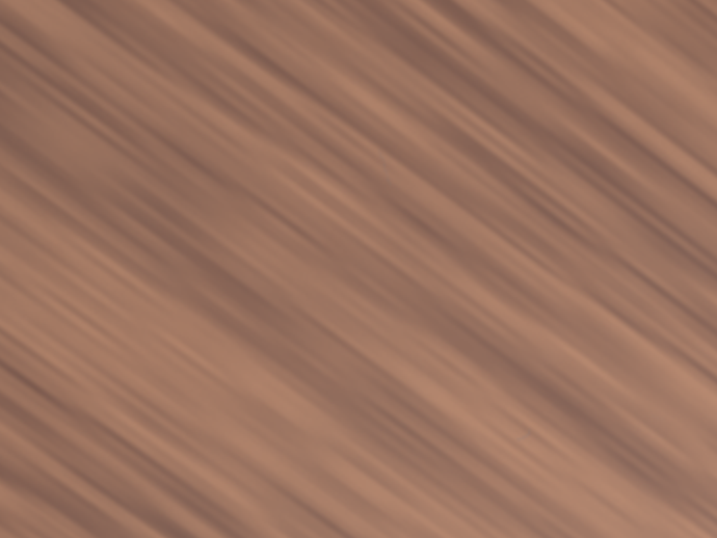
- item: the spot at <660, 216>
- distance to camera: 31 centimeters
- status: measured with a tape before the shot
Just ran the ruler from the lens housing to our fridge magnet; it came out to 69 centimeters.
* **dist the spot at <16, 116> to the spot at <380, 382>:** 12.8 centimeters
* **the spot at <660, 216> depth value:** 31 centimeters
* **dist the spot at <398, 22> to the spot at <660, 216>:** 9.5 centimeters
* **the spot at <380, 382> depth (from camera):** 31.6 centimeters
